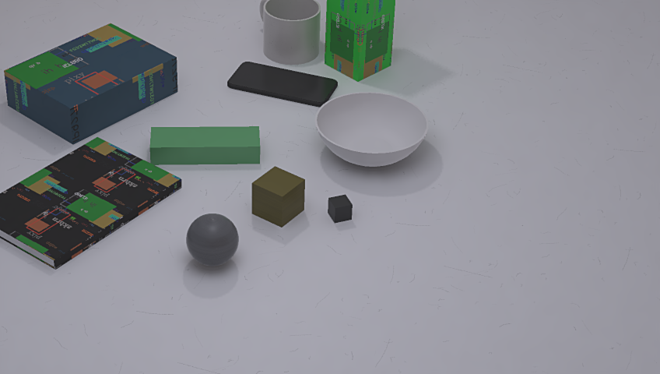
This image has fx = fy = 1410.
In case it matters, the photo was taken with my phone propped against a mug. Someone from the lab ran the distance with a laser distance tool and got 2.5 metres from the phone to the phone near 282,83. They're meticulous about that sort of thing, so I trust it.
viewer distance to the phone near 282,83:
2.5 metres
